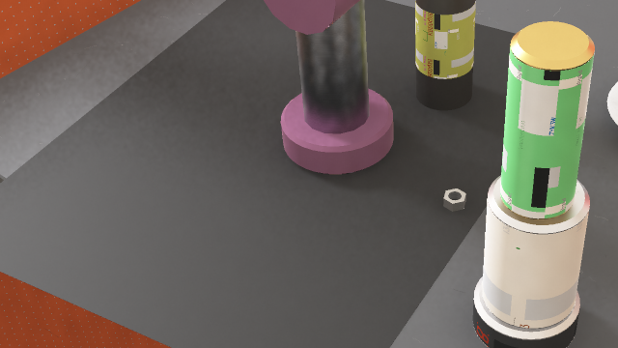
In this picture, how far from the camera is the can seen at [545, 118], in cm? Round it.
The depth is 64 cm.

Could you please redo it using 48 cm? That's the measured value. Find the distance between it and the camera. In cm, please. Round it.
You said it's 48 cm.

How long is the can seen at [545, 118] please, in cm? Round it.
It's 10 cm long.

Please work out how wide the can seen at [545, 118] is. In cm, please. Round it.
4 cm wide.

